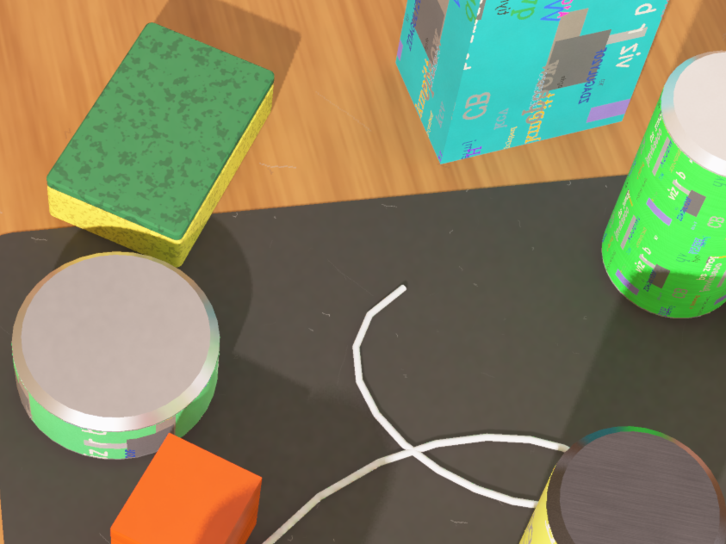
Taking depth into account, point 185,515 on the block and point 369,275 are 6.5 in apart.
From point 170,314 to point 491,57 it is 7.1 in.
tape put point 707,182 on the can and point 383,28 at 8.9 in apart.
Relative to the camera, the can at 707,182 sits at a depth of 28 in.
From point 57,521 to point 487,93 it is 10.5 in.
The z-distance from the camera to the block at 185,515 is 26.9 in.
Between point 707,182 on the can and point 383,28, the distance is 8.9 in.
